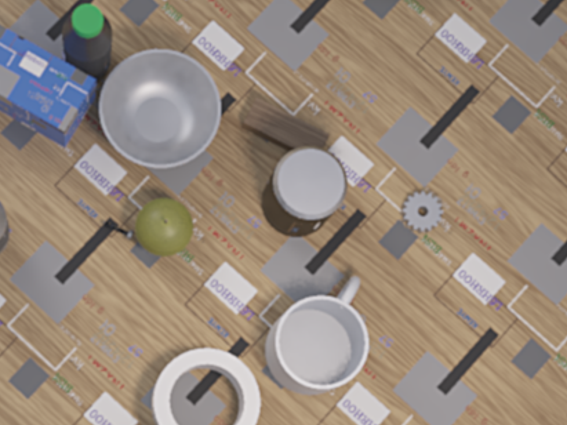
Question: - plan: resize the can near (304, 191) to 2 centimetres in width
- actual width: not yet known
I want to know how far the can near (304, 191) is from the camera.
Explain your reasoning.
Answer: Actual size: about 7.1 cm
Endpoints: (276, 167), (330, 214)
Size in the image = sqrt((330 - 276)^2 + (214 - 167)^2) = 72 px
Focal length: about 1540 px
Distance from the camera = focal length * actual size / size in the image = 1540 * 7.1 / 72 = 151.9 cm
